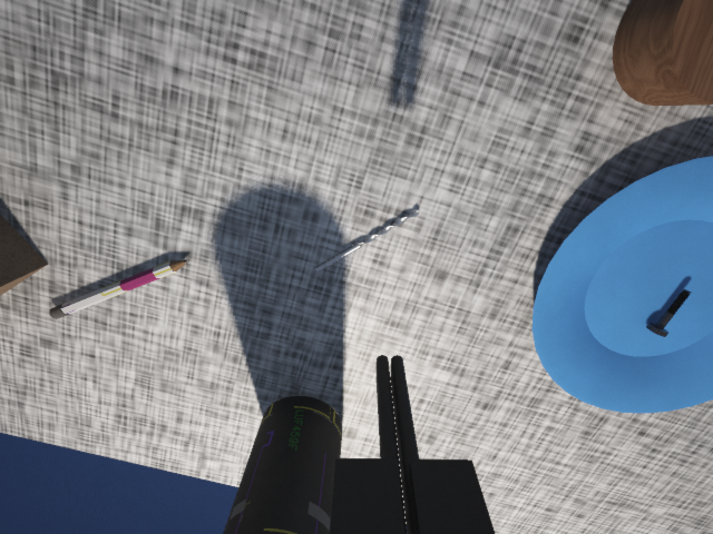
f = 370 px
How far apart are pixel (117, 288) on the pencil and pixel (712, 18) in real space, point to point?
Approx. 28.2 cm

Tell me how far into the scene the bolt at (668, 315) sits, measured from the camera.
Approx. 19.5 cm

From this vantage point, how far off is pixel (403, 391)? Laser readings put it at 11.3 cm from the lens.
11.3 cm

